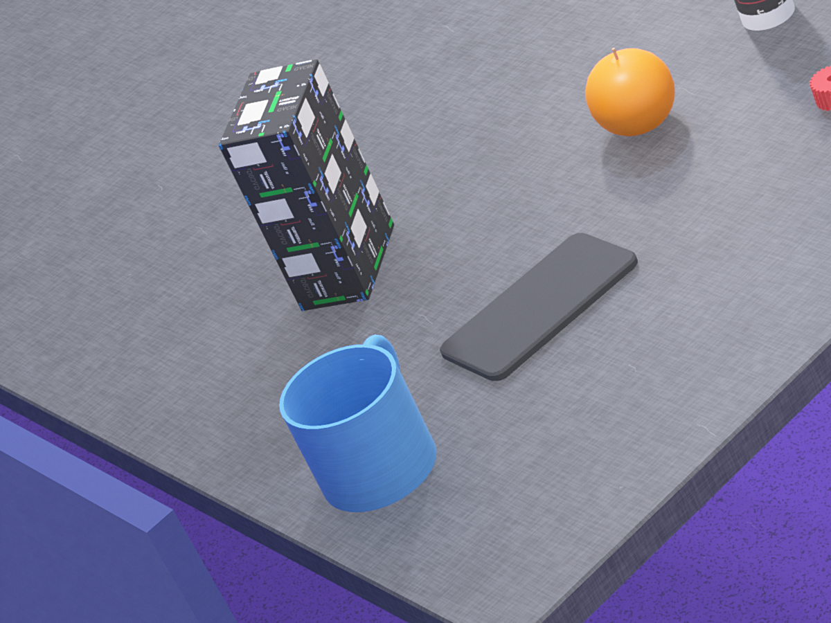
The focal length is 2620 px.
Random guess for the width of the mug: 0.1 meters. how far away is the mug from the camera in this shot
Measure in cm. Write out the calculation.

Actual size: about 8.6 cm
Opposite edges: (301, 453), (415, 404)
Size in the image = sqrt((415 - 301)^2 + (453 - 404)^2) = 124 px
Depth = focal length * actual size / size in the image = 2620 * 8.6 / 124 = 181.7 cm
